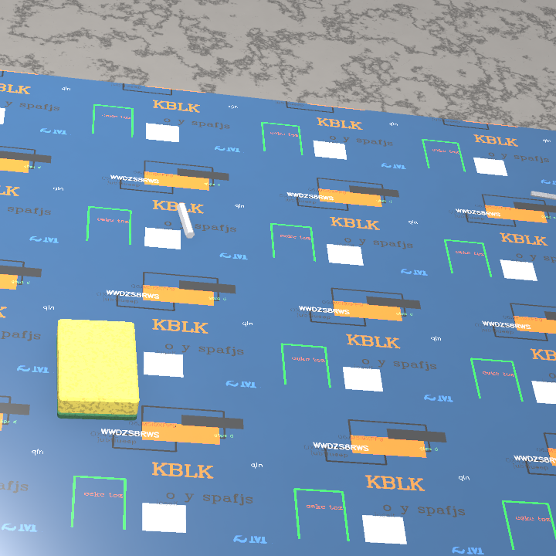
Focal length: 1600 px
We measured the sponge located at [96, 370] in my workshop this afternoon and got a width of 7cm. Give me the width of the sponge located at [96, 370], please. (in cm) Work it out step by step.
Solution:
Actual span: about 7.0 cm (from the question)
So the width is 7.0 cm.
